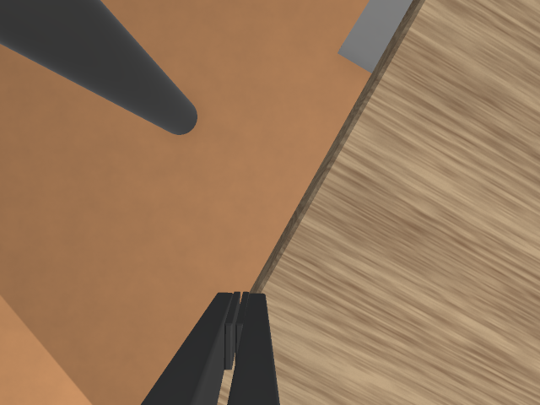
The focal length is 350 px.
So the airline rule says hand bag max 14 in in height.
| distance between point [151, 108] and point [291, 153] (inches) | 15 |
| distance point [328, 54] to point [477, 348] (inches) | 31 |
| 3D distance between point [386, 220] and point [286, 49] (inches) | 30 |
